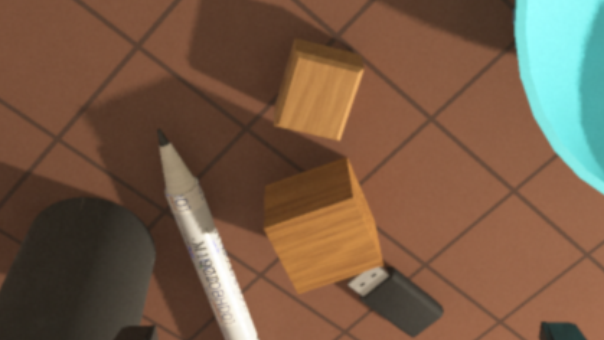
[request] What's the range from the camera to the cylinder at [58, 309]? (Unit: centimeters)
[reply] 23 centimetres
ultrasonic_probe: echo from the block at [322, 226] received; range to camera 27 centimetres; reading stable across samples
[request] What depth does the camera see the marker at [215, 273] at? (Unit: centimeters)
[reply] 30 centimetres
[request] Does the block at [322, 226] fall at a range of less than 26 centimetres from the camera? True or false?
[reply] False
